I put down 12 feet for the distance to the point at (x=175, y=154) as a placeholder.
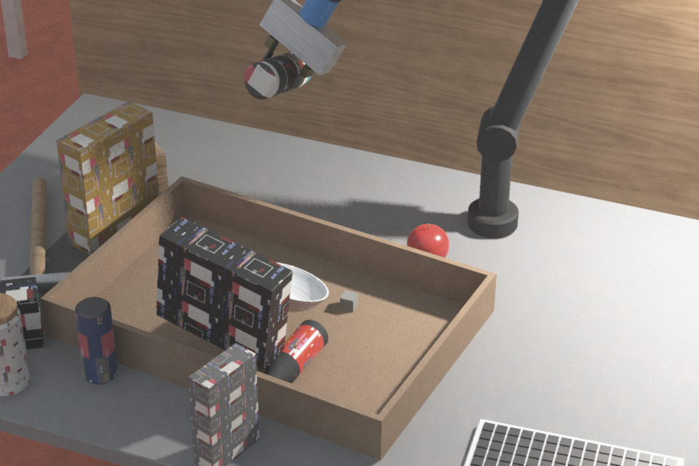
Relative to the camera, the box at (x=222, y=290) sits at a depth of 7.6 feet.
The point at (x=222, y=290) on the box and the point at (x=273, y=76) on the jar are 1.5 feet apart.
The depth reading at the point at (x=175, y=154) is 9.7 feet.
